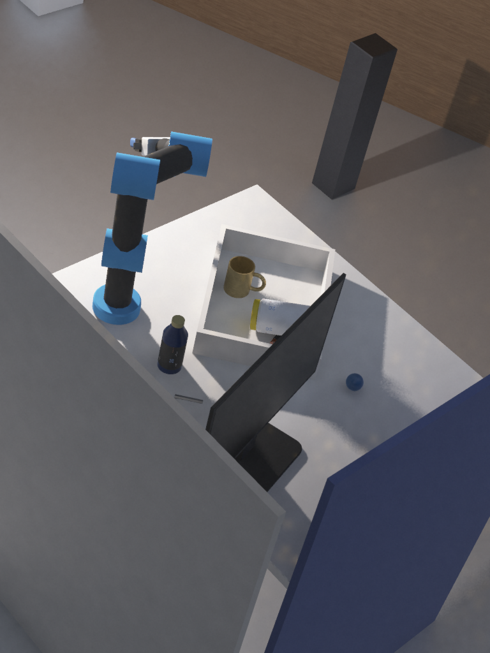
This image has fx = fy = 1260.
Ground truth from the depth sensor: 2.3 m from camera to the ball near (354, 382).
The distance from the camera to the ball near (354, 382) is 2.3 m.
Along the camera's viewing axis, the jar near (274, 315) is 2.3 m out.
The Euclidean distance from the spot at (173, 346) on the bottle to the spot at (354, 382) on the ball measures 0.3 m.
